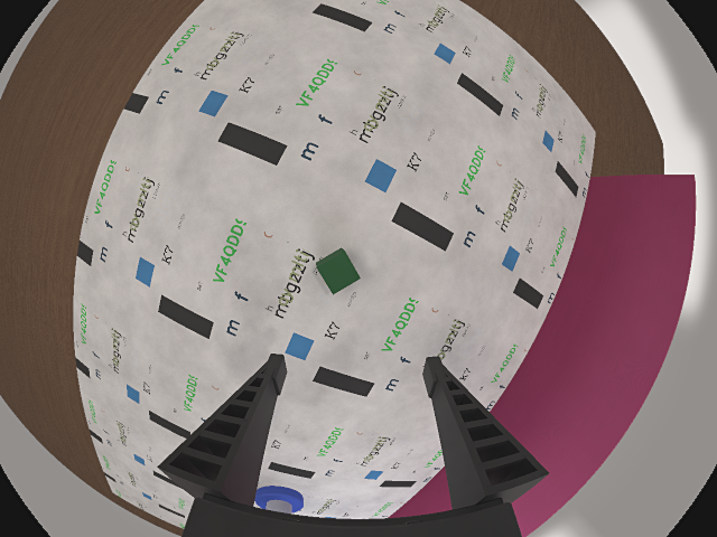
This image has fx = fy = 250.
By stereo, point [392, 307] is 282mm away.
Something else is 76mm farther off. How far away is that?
That would be 358mm.
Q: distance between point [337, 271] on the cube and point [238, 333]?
It comes to 138mm.
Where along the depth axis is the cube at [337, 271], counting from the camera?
The depth is 233mm.
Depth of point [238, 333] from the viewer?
It's 256mm away.
